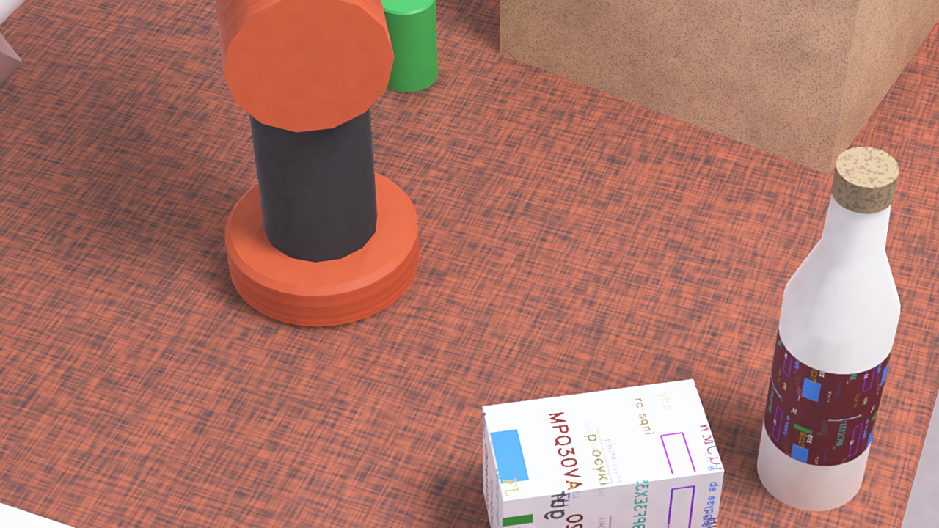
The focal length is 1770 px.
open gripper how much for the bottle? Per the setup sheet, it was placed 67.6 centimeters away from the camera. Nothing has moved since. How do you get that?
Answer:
Distance = 67.6 cm (your figure)
Edge pixels: (779, 317), (893, 339)
Size in the image = √((893 − 779)² + (339 − 317)²) = 116 px
Physical size = distance × size in the image / focal length = 67.6 × 116 / 1770 = 4.4 cm
